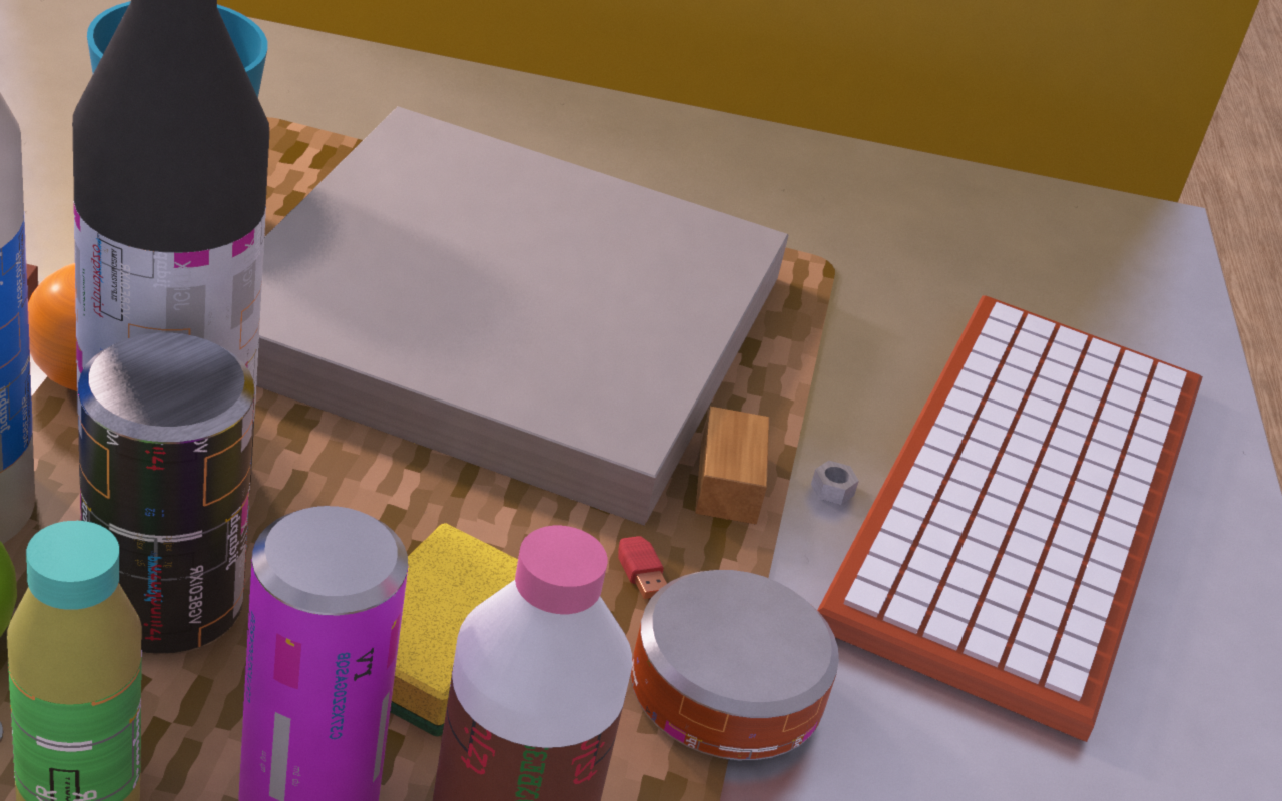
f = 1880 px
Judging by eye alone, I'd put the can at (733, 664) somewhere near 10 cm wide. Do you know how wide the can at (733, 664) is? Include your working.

Depth ≈ 77.7 cm
Edge pixels: (637, 638), (830, 691)
Size in pixels = √((830 − 637)² + (691 − 638)²) = 200 px
Physical size = depth × size in pixels / focal length = 77.7 × 200 / 1880 = 8.3 cm
